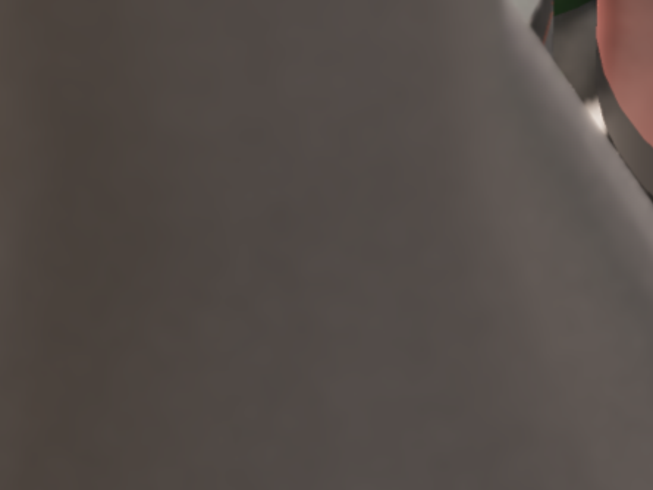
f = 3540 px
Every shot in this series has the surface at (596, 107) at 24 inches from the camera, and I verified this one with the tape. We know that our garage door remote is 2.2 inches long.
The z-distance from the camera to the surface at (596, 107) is 24 inches.
